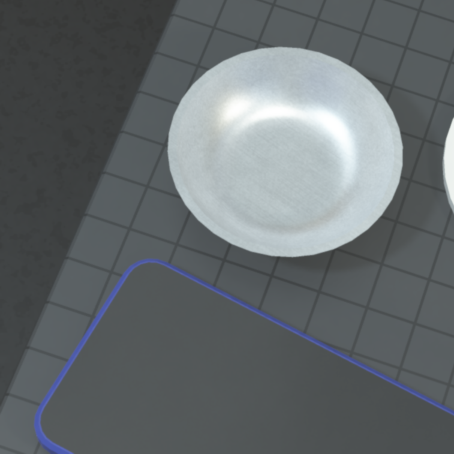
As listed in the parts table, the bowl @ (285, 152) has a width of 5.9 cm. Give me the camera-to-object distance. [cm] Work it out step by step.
Actual span = 5.9 cm (your figure)
Opposite edges: (168, 151), (402, 151)
Span in the image = 402 - 168 = 234 px
Focal length ≈ 1710 px
Distance from the camera = focal length * actual span / span in the image = 1710 * 5.9 / 234 = 43.1 cm
